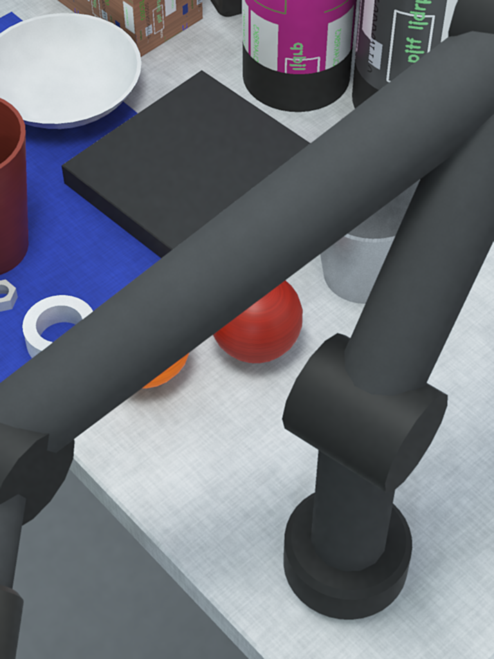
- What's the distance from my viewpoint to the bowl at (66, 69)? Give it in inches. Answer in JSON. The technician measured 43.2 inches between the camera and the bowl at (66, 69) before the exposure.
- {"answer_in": 43.2}
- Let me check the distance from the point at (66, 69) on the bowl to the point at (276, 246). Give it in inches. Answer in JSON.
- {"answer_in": 21.2}
